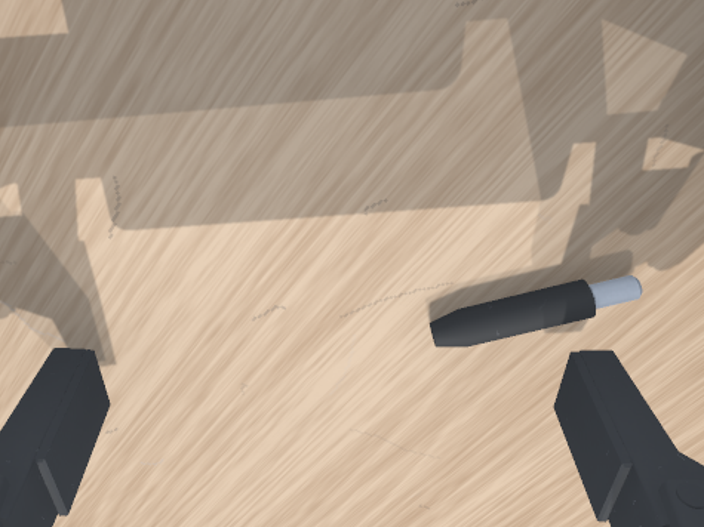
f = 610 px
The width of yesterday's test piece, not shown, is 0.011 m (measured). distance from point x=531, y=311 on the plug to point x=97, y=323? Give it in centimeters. 9.6
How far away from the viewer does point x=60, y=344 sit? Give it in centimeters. 13.7
